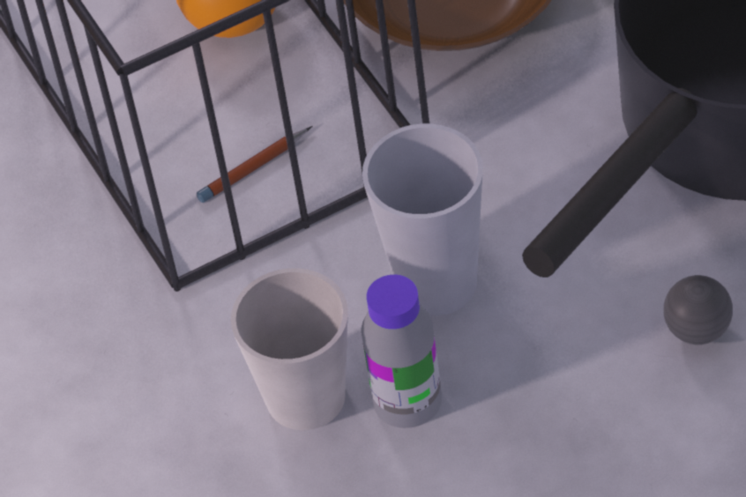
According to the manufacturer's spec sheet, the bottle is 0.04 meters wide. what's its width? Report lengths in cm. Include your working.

Real span ≈ 4.0 cm (as stated)
No estimate is needed, so the answer is 4.0 cm.
